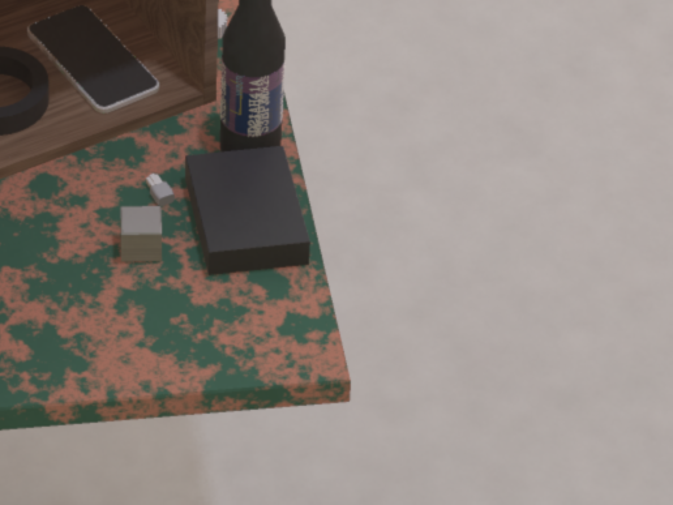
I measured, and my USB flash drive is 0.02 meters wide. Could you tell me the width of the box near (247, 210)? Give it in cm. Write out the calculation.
Distance ≈ 319.5 cm
Edge pixels: (194, 215), (299, 204)
Apparent size = √((299 - 194)² + (215 - 204)²) = 106 px
Focal length ≈ 3390 px
True size = distance · apparent size / focal length = 319.5 · 106 / 3390 = 10.0 cm
